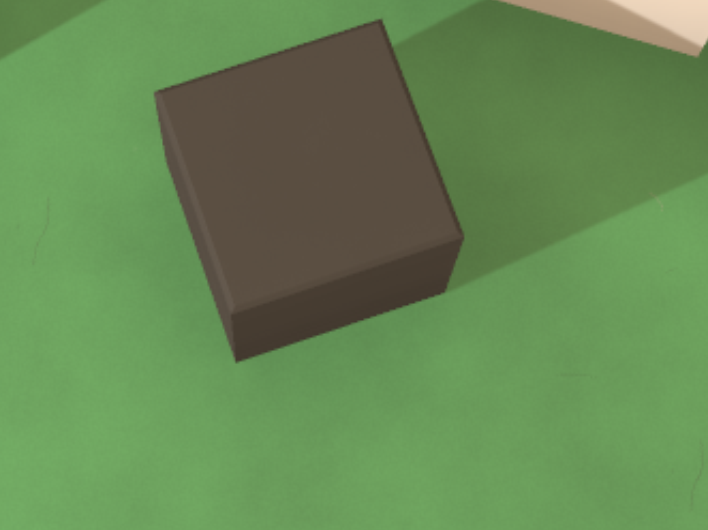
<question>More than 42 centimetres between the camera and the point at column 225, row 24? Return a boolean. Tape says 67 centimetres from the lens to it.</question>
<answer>True</answer>
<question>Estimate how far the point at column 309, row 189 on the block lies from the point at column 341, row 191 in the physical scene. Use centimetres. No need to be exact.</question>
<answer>1 centimetre</answer>
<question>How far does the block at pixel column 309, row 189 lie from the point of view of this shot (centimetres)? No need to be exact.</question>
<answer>The depth is 58 centimetres.</answer>
